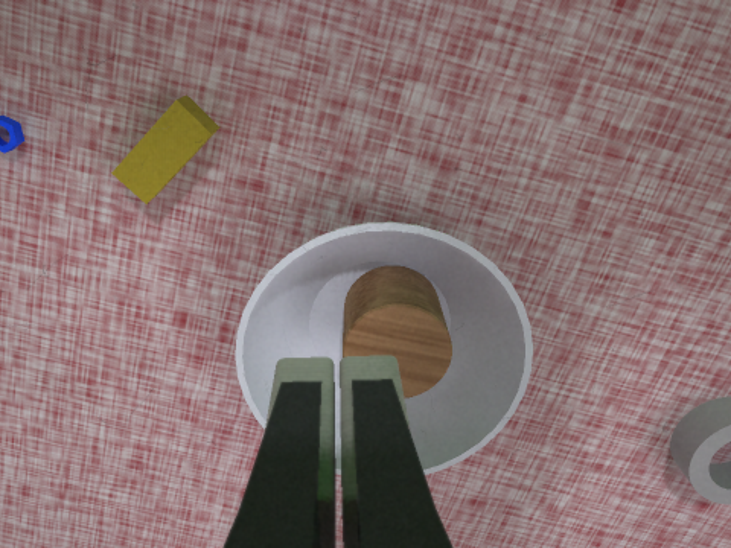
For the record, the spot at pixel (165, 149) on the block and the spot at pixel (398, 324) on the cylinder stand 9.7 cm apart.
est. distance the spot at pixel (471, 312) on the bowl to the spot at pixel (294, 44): 11.5 cm
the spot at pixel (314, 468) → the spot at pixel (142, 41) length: 17.9 cm
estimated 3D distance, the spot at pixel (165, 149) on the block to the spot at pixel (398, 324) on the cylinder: 9.7 cm
